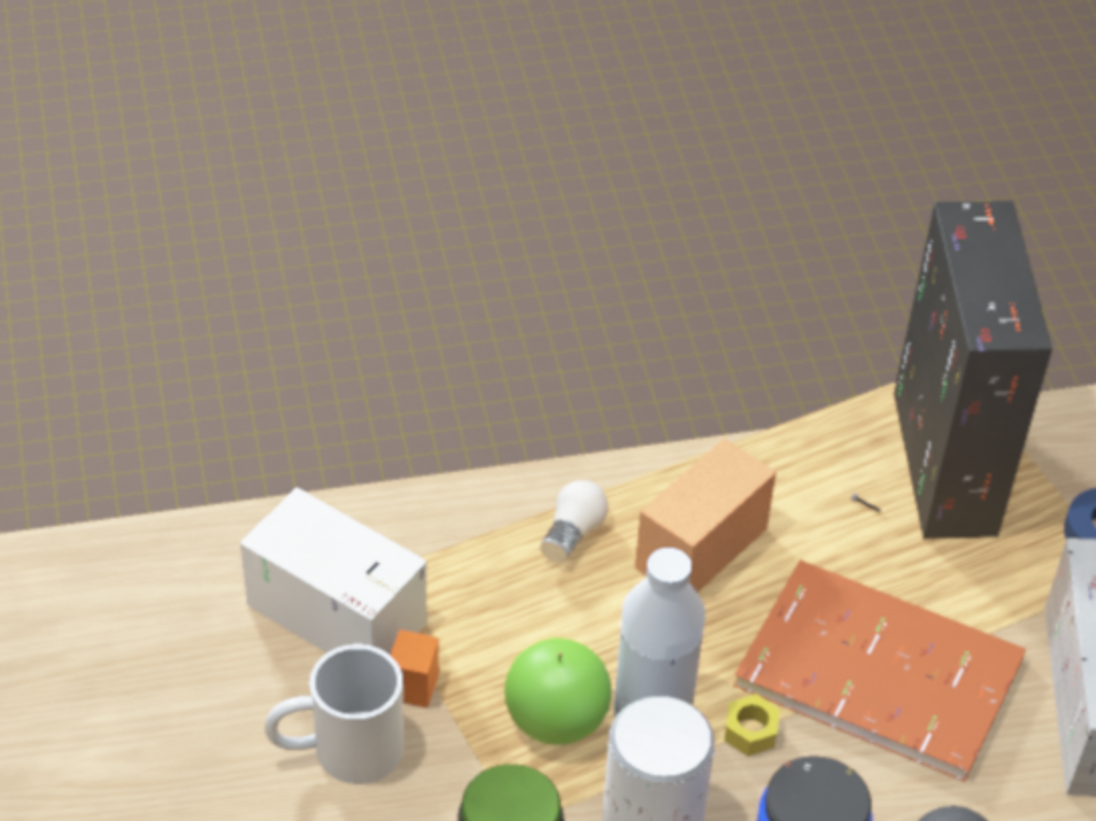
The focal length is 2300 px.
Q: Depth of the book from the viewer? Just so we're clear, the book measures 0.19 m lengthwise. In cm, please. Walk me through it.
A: Actual size = 19.0 cm (from the question)
Endpoints: (766, 620), (995, 715)
Size in the image = √((995 - 766)² + (715 - 620)²) = 248 px
Distance = focal length × actual size / size in the image = 2300 × 19.0 / 248 = 176.2 cm
